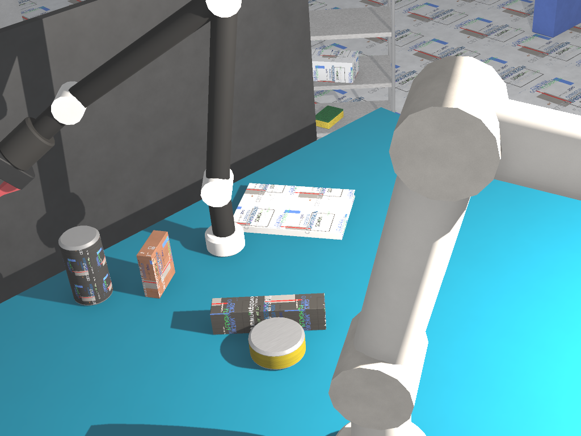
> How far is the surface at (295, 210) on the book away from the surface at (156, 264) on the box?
1 ft.
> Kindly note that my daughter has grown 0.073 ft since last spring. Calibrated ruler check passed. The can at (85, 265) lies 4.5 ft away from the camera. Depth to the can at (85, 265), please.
4.5 ft.
